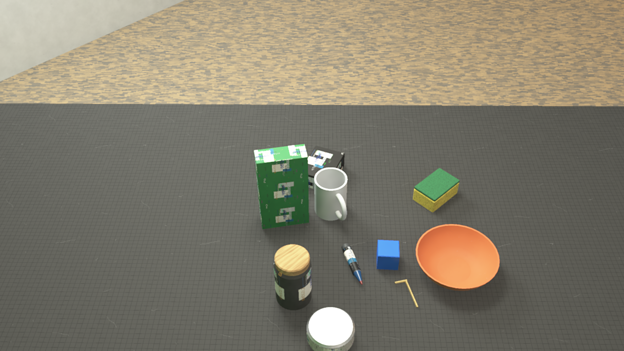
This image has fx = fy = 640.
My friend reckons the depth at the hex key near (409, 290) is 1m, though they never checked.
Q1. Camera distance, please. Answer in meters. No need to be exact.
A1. 1.2m.

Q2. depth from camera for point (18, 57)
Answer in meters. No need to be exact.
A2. 3.2m.

